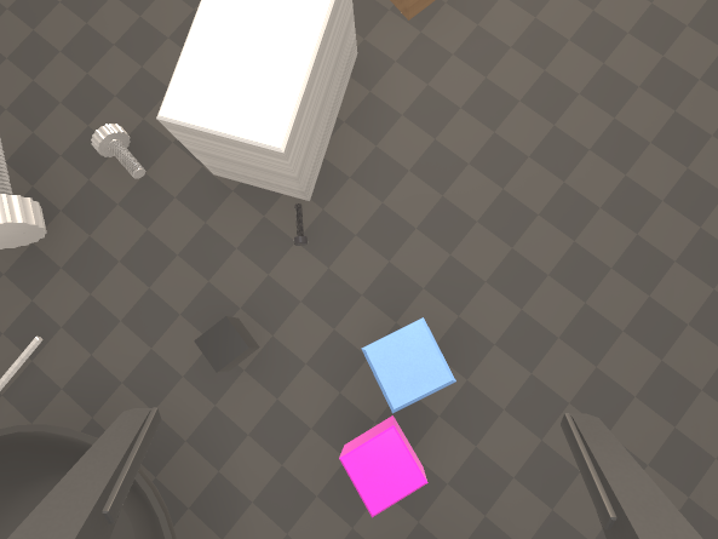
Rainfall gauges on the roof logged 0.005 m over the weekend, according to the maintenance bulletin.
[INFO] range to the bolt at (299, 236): 0.252 m
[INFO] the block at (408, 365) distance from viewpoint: 0.213 m
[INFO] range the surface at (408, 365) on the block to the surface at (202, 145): 0.141 m
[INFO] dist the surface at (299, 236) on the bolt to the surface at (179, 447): 0.13 m
